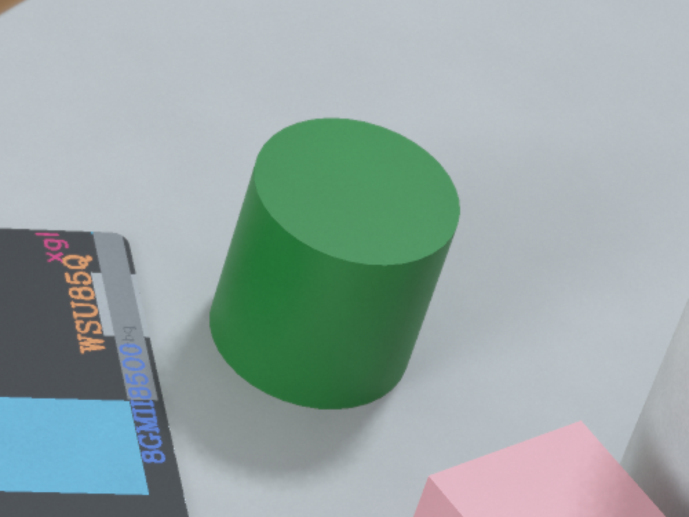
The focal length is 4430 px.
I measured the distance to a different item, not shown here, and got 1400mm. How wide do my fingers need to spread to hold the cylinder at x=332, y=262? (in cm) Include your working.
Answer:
Depth ≈ 84.1 cm
Edge pixels: (235, 231), (431, 296)
Span in the image = √((431 - 235)² + (296 - 231)²) = 206 px
True span = depth × span in the image / focal length = 84.1 × 206 / 4430 = 3.9 cm
